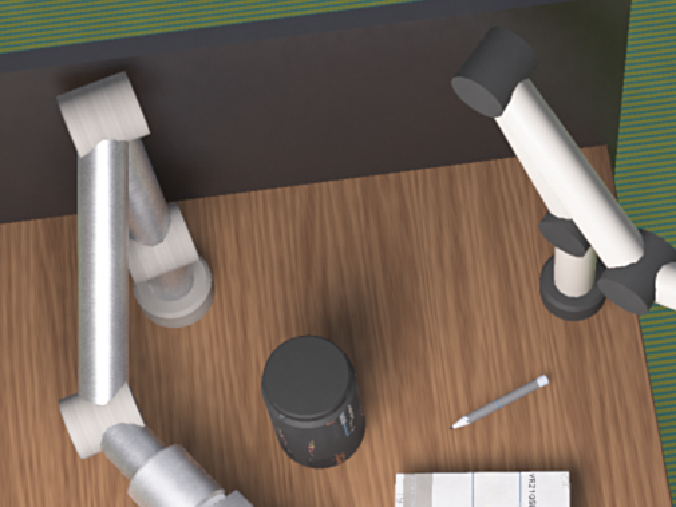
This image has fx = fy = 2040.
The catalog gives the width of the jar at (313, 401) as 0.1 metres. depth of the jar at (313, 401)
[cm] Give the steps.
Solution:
Physical size: about 10.0 cm (your figure)
Opposite edges: (271, 416), (358, 387)
Size in the image = sqrt((358 - 271)^2 + (416 - 387)^2) = 92 px
Depth = focal length * physical size / size in the image = 2040 * 10.0 / 92 = 221.7 cm
